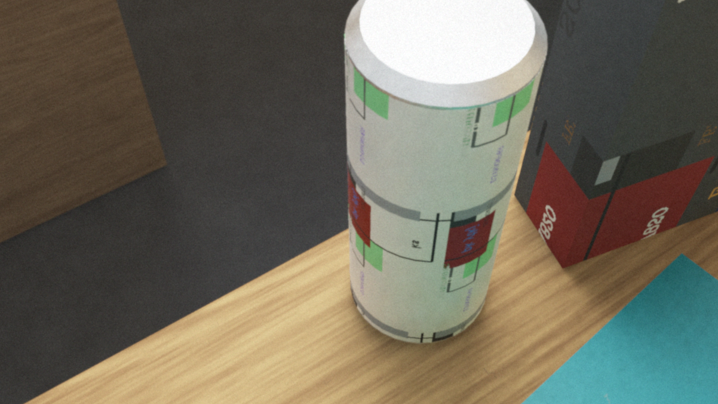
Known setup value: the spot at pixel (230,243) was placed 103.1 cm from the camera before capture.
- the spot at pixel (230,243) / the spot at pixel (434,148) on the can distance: 90.4 cm.
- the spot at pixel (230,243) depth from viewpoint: 103.1 cm.
